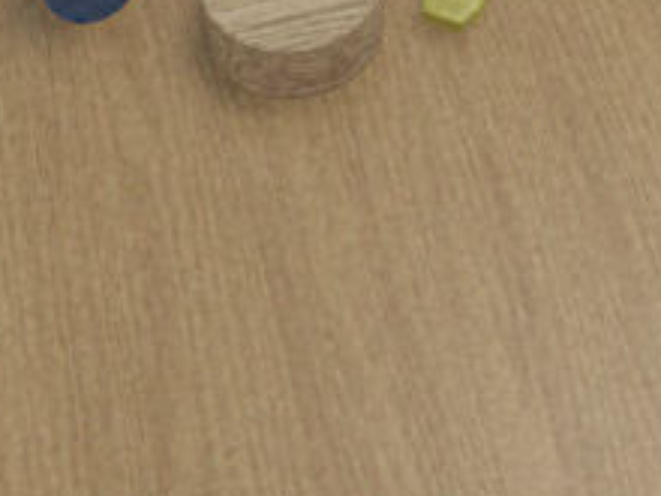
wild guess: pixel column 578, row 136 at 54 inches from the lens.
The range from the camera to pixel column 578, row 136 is 13 inches.
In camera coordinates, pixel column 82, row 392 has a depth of 12 inches.
